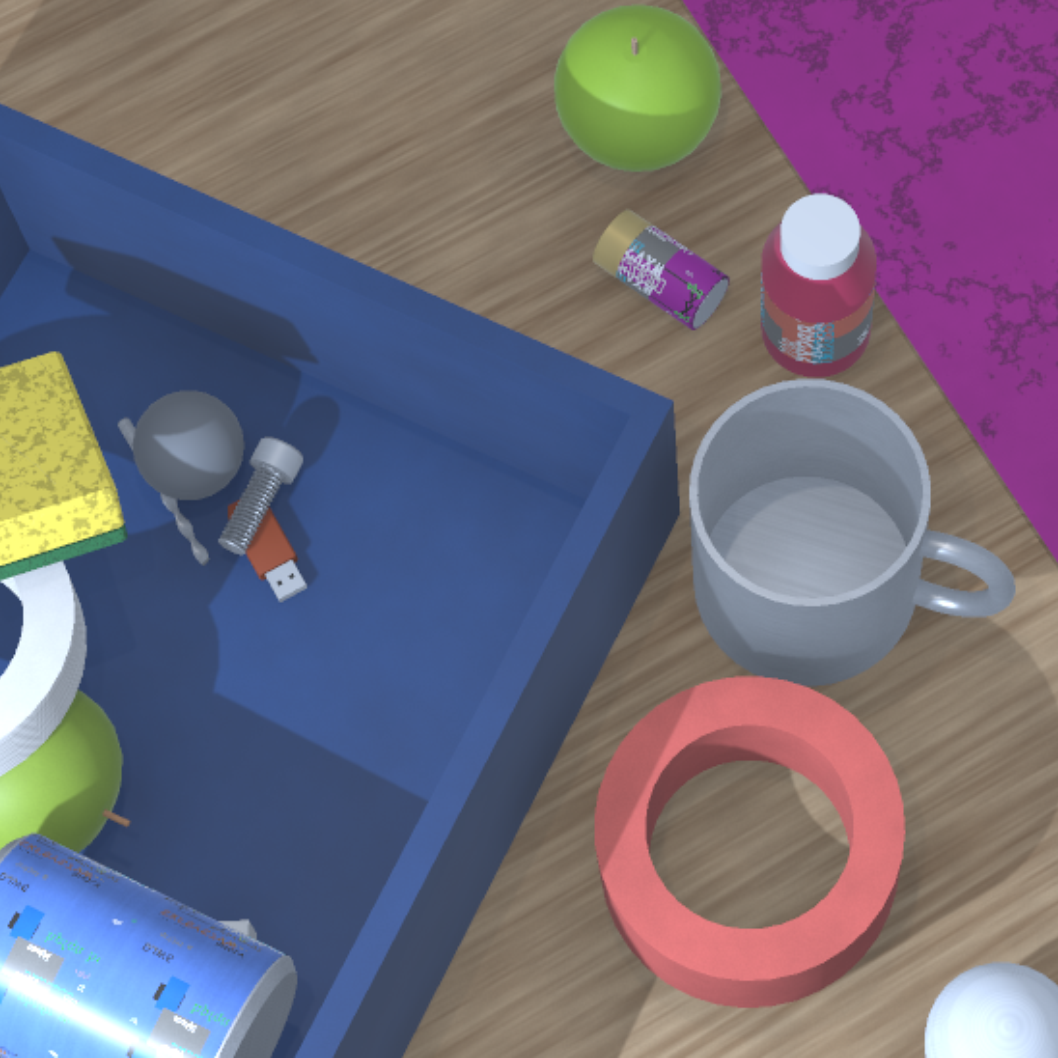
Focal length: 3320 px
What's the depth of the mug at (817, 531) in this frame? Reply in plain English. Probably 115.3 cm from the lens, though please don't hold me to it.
The mug at (817, 531) sits about 130.2 cm away.
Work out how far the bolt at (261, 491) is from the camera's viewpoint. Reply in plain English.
Somewhere near 129.3 cm.
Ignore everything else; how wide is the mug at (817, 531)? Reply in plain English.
About 9.5 cm across.
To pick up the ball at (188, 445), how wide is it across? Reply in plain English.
My estimate is 4.1 cm.
